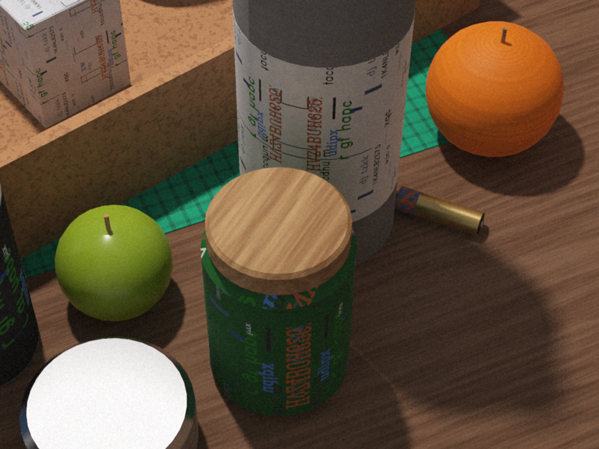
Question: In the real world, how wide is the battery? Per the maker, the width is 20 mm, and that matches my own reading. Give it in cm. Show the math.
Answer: True span = 2.0 cm (given)
Answer: 2.0 cm
